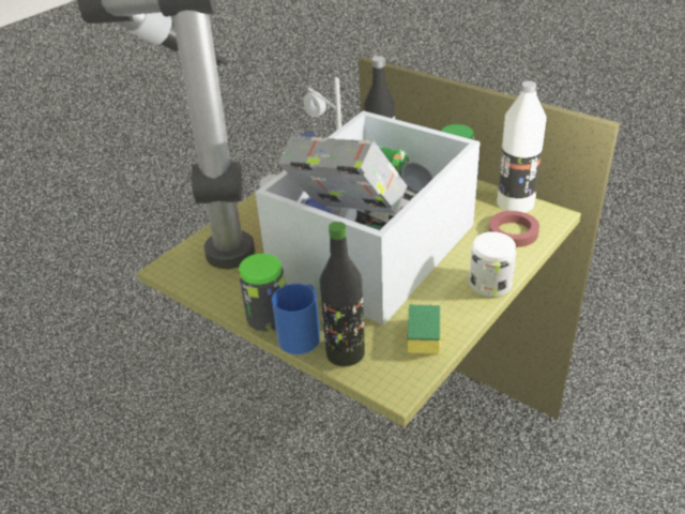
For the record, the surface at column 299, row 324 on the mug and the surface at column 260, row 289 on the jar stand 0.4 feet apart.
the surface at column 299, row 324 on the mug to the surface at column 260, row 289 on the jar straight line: 0.4 feet
